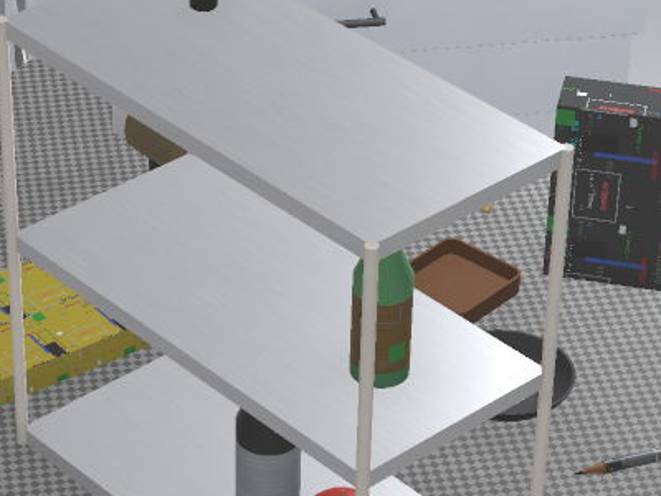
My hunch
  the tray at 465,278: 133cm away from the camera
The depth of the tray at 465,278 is 277cm.
